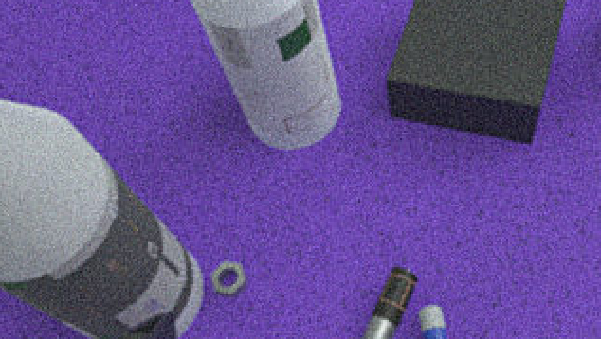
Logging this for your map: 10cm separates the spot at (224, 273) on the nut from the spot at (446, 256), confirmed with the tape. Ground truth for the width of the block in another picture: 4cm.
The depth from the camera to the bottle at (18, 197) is 19cm.
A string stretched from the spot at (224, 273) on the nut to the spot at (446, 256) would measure 10cm.
